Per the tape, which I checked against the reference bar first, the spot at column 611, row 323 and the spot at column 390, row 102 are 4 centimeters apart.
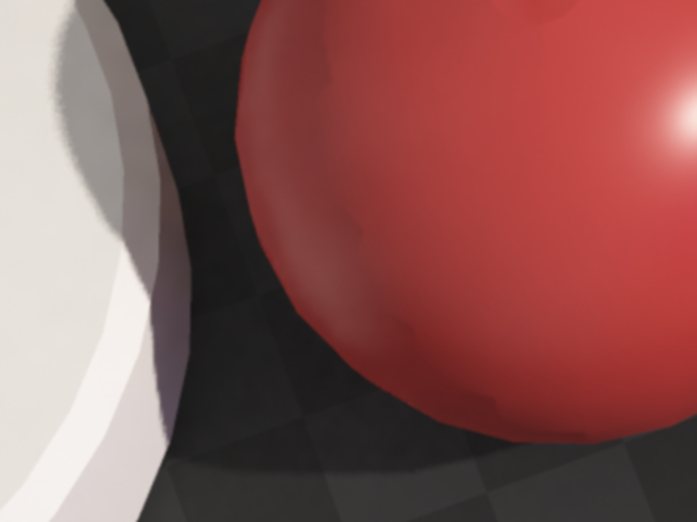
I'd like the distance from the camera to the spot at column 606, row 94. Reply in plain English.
The depth of the spot at column 606, row 94 is 64.4 centimeters.

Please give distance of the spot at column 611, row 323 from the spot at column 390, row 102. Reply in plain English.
The straight-line distance between the spot at column 611, row 323 and the spot at column 390, row 102 is 4 centimeters.

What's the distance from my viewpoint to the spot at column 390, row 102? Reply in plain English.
The scene depth at the spot at column 390, row 102 is 65 centimeters.

